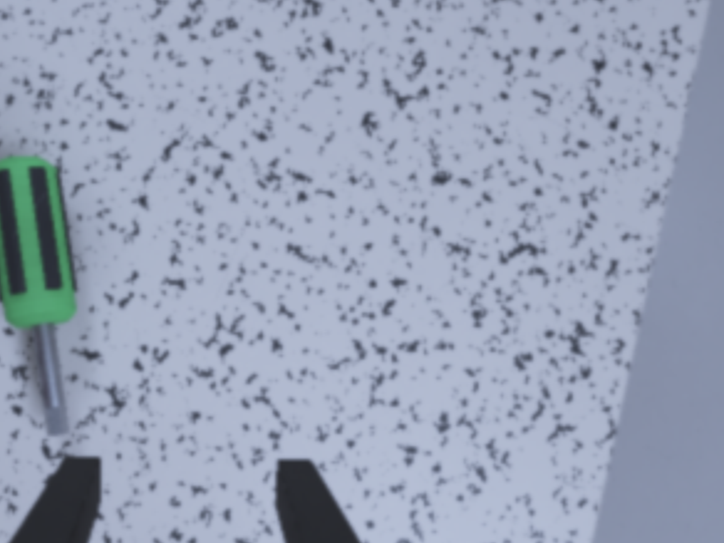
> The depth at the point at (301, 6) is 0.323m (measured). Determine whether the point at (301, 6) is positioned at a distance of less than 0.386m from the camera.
yep
